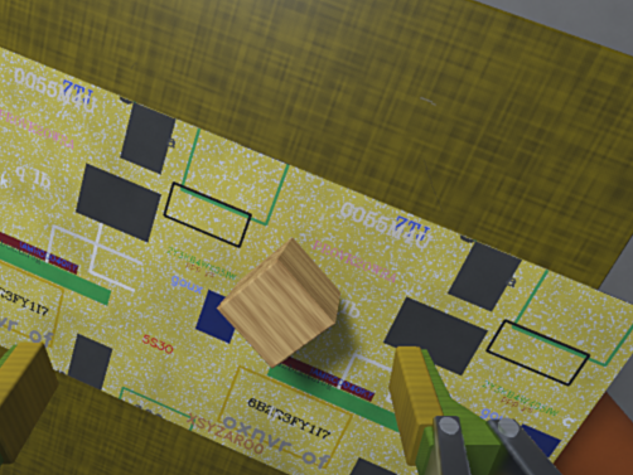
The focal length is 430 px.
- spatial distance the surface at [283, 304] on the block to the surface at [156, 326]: 119 mm.
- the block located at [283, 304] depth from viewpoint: 232 mm.
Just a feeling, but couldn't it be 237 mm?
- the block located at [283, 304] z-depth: 232 mm.
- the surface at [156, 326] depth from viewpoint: 299 mm.
